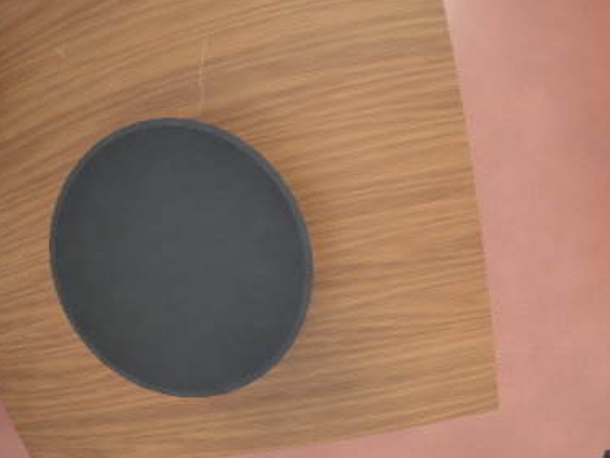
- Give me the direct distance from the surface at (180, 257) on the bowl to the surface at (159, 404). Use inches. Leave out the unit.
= 3.3
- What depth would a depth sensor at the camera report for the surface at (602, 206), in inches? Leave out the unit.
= 7.3
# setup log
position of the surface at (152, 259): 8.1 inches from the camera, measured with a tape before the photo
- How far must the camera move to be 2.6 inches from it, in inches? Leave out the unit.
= 5.5
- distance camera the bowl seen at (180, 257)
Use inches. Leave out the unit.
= 8
